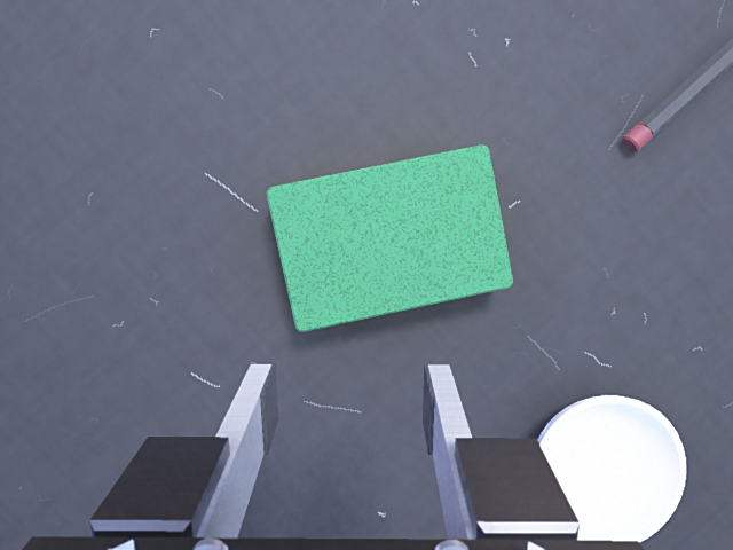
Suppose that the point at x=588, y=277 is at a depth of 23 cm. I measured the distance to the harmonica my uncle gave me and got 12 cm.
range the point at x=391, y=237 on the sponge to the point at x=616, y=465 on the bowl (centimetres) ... 14
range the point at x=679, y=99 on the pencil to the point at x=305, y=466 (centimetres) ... 22
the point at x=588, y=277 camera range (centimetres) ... 23
